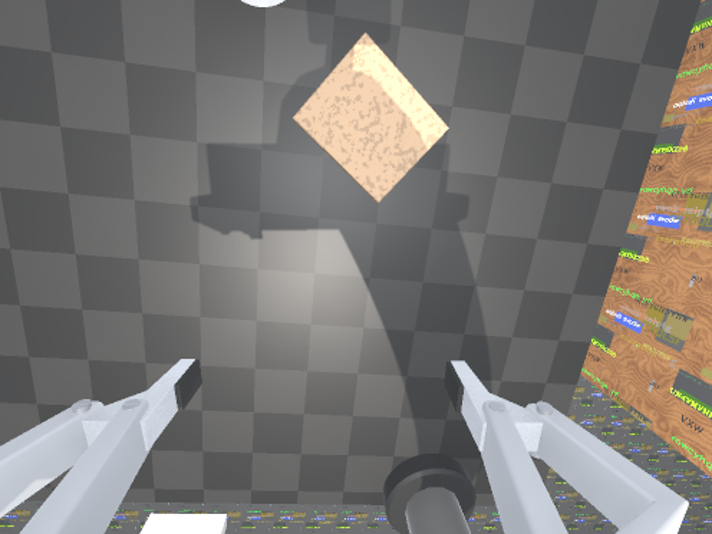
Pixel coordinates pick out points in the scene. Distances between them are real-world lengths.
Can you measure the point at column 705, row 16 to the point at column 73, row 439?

833 millimeters

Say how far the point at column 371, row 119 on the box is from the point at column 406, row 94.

28 millimeters

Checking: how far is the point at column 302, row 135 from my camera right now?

233 millimeters

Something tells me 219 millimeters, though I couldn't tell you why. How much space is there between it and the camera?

233 millimeters

